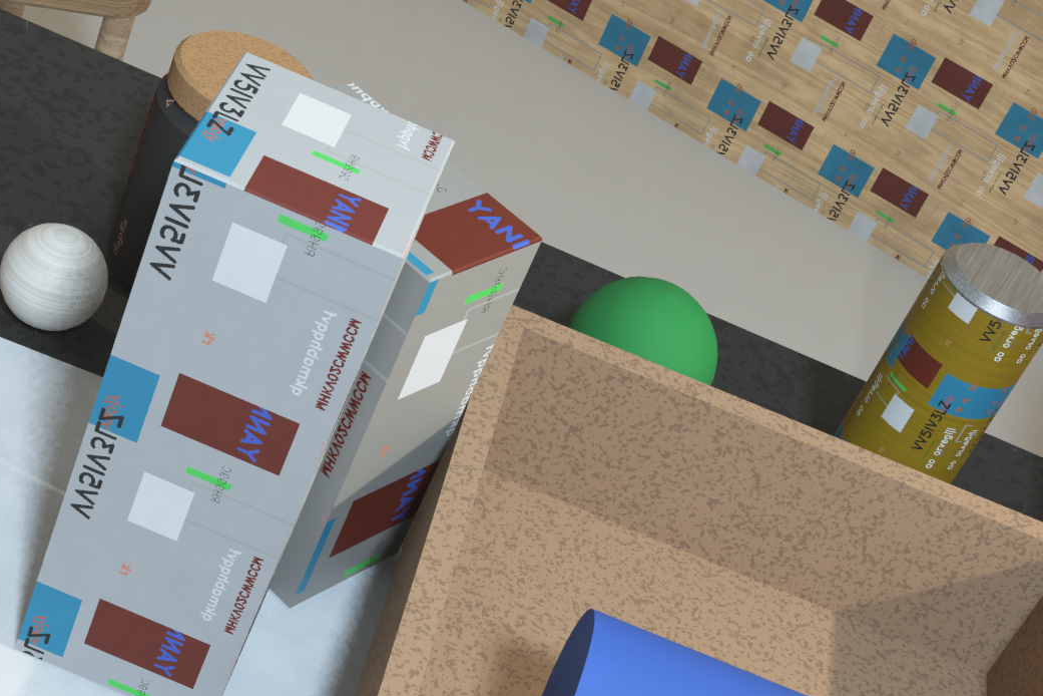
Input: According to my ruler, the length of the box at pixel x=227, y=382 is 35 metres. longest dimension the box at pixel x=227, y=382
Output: I think there's been a mix-up: it looks like 0.22 metres, not 35 metres.
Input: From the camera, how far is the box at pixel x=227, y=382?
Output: about 0.68 metres
